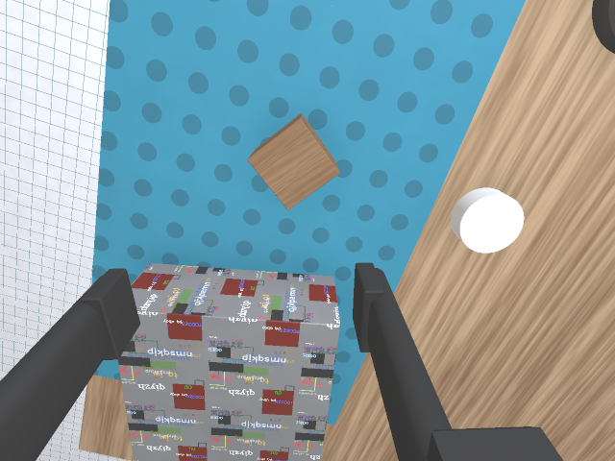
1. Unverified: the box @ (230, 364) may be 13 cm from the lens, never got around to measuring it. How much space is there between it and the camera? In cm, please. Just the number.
32
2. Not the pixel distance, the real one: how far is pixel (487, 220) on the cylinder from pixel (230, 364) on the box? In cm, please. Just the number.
27.1
